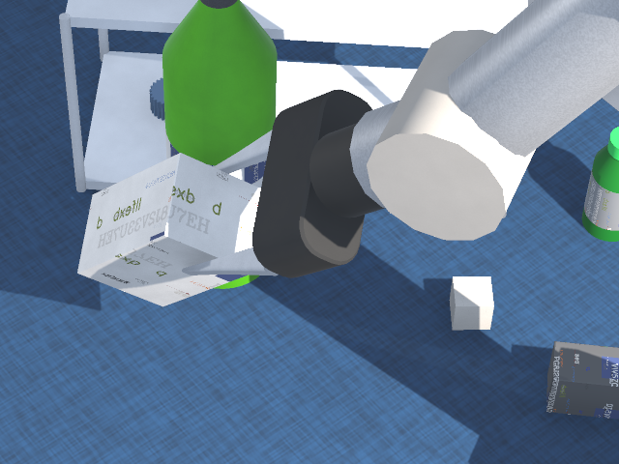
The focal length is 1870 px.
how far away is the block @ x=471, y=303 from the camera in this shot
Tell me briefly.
Relative to the camera, the block @ x=471, y=303 sits at a depth of 1.54 meters.

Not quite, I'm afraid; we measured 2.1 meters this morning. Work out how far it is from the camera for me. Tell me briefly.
The distance between the lens and the block @ x=471, y=303 is 2.1 meters.

